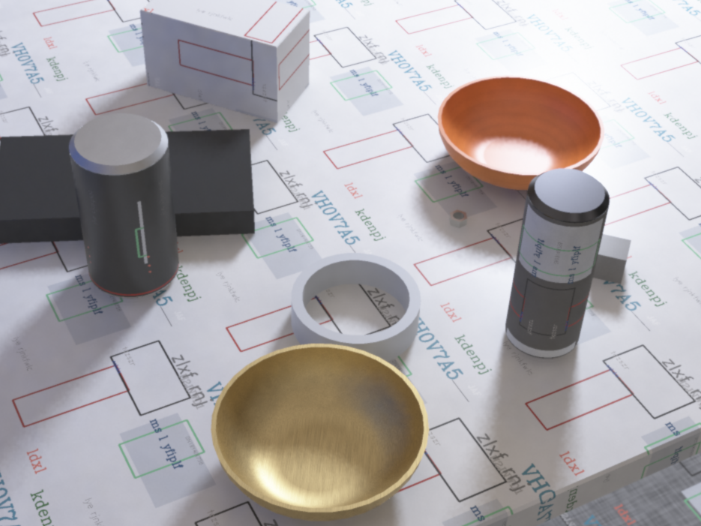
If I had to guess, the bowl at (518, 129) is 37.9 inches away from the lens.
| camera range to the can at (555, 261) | 31.3 inches. |
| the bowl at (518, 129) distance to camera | 41.4 inches. |
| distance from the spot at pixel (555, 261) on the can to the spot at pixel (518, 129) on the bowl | 11 inches. |
